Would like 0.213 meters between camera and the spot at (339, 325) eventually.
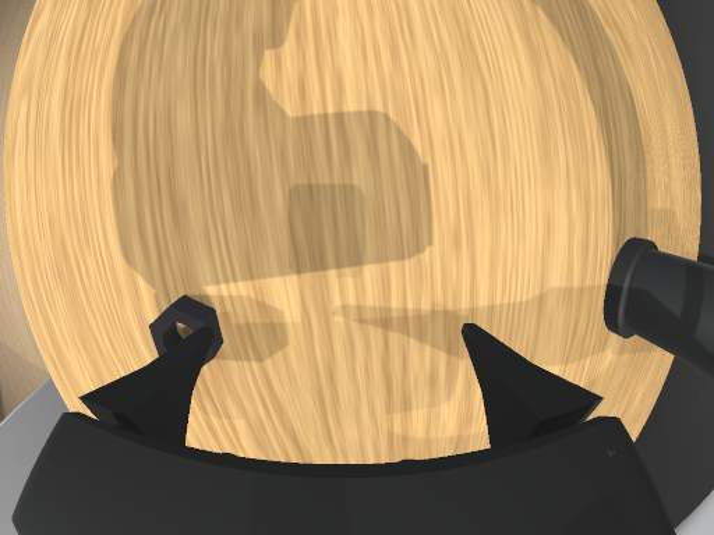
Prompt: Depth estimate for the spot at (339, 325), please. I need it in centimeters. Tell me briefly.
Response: Looks like 14 centimeters.

